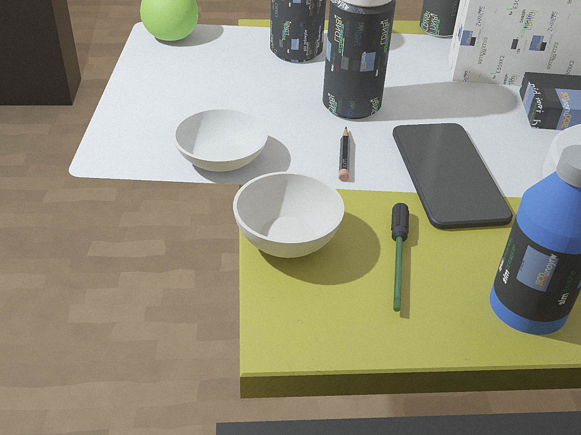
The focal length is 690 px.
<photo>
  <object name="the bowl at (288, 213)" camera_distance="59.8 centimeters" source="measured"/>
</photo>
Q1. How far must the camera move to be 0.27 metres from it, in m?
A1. 0.328 metres

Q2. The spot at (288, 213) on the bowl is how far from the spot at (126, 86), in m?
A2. about 0.28 metres

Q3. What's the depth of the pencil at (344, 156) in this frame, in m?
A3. about 0.659 metres

